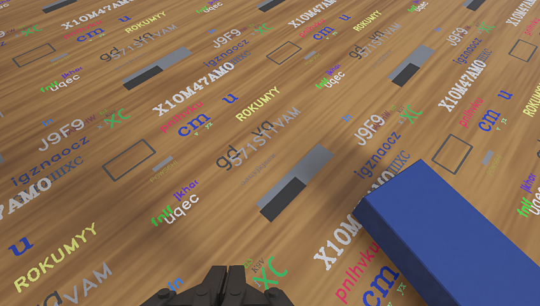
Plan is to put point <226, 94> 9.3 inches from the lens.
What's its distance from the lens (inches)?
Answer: 9.1
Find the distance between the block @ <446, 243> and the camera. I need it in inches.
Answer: 5.5
